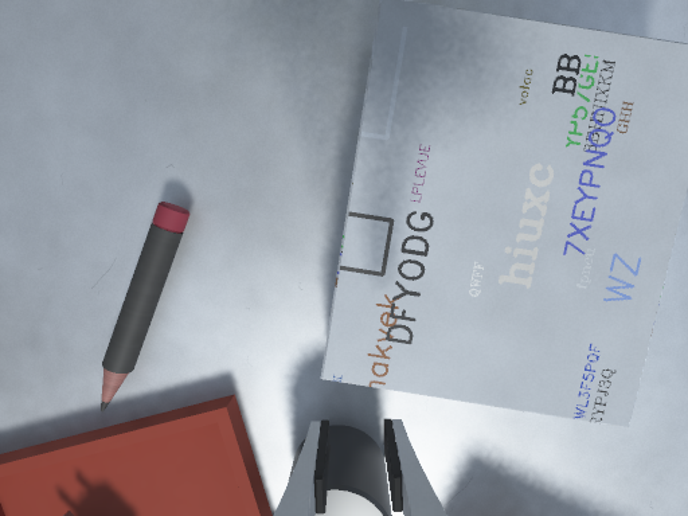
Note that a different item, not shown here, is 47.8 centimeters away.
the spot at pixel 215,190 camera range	18.8 centimeters.
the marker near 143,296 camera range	18.1 centimeters.
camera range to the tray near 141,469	20 centimeters.
